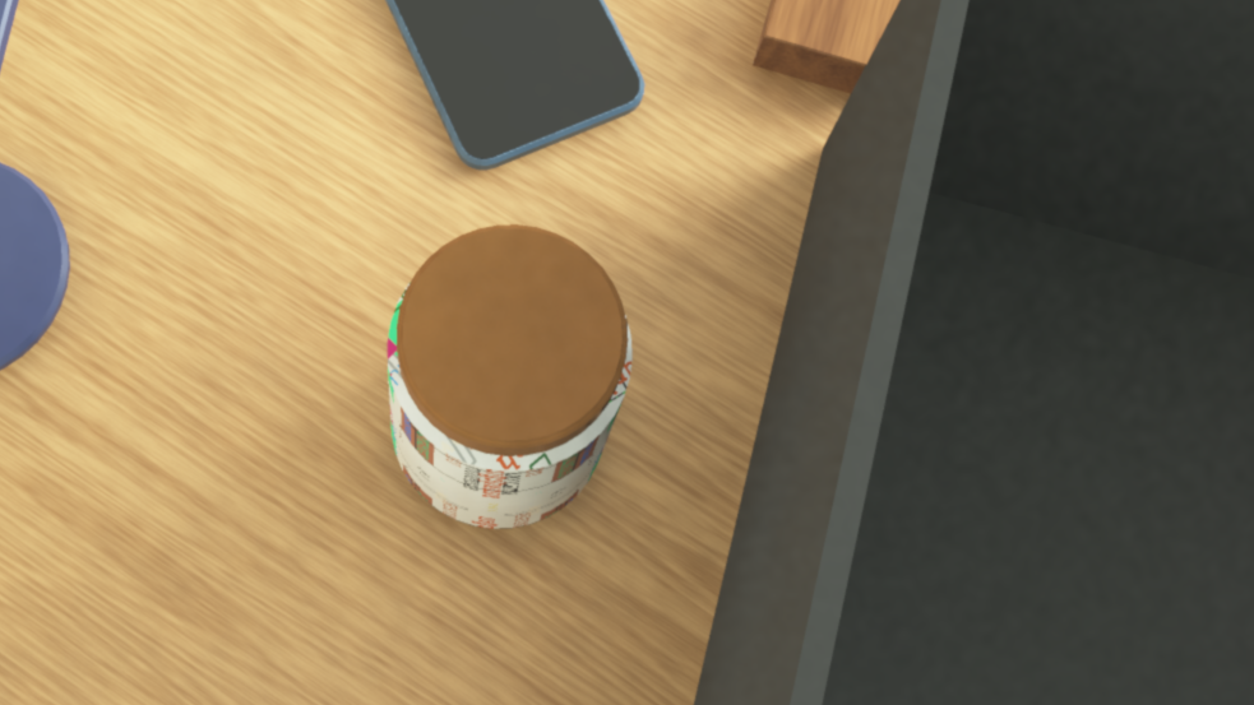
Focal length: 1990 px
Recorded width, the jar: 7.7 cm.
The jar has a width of 7.7 cm.
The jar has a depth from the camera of 61.7 cm.
